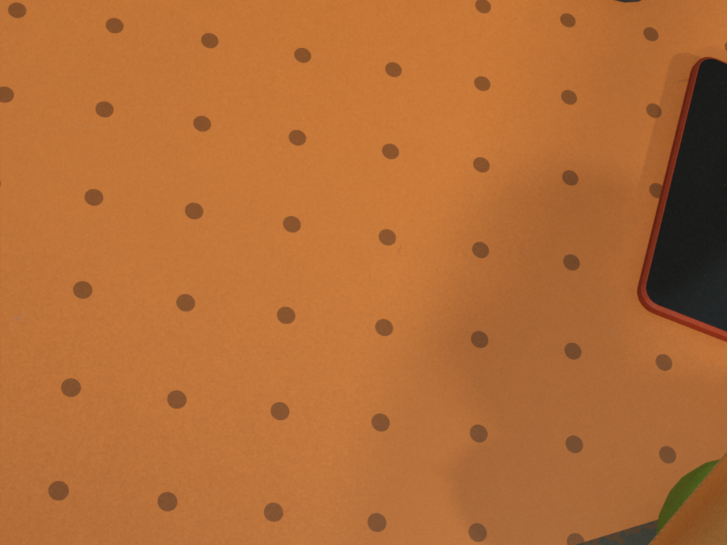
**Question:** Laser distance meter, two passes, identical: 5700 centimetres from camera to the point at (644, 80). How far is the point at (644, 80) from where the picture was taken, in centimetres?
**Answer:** That 5700 centimetres doesn't fit this picture. I'd estimate 84.5 centimetres.

